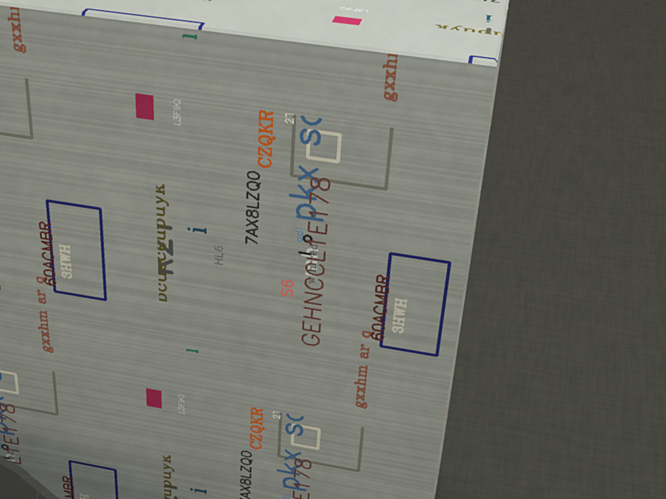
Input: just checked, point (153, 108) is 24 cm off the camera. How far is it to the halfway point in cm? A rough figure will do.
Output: 12 cm
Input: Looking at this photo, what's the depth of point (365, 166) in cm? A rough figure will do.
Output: about 24 cm
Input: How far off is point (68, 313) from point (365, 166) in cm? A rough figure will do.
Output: about 9 cm
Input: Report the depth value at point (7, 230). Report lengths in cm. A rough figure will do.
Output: about 26 cm
